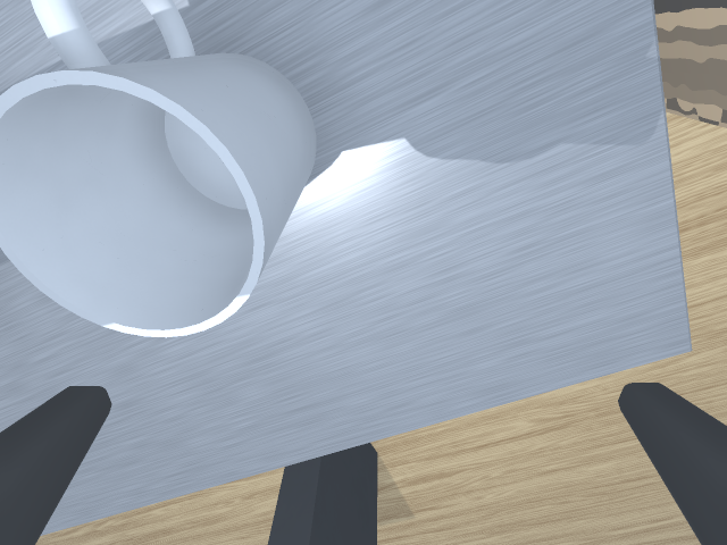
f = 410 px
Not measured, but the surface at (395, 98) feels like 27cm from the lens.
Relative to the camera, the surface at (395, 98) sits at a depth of 19.6cm.
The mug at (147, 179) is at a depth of 18.6cm.
